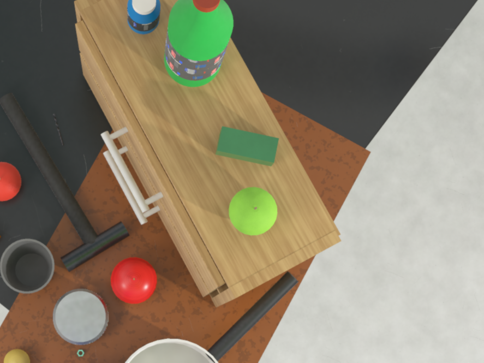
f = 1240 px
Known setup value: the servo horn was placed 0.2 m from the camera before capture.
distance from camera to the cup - 1.9 m
